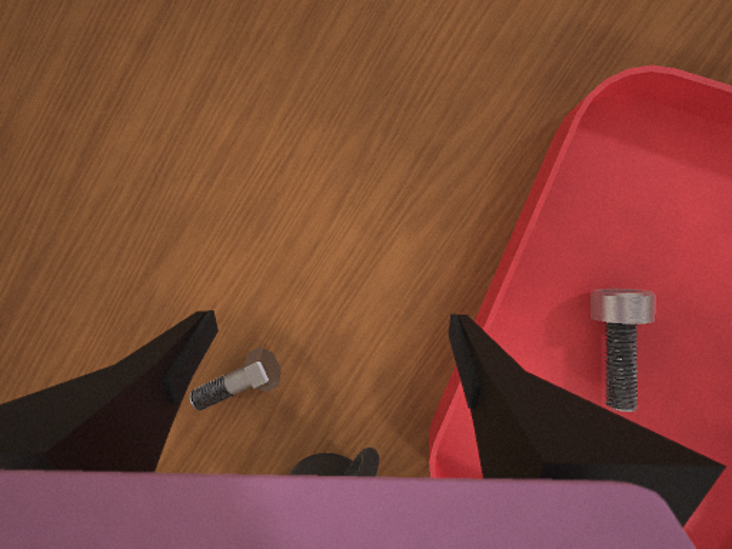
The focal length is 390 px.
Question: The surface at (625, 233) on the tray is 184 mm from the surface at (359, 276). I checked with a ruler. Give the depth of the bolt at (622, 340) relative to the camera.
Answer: 243 mm from the camera.

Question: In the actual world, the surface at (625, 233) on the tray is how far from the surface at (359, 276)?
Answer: It comes to 184 mm.

